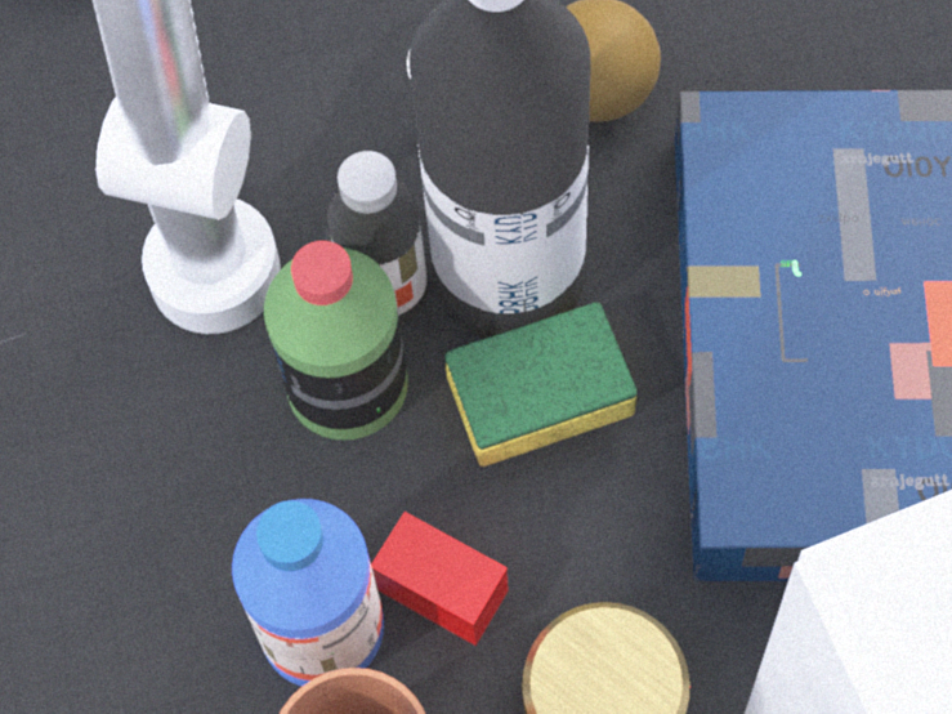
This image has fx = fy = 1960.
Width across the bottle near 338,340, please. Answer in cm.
6.5 centimeters
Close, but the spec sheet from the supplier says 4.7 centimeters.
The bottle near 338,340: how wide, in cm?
4.7 centimeters
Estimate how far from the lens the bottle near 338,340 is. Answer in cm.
72.8 centimeters
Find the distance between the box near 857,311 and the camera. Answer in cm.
77.7 centimeters
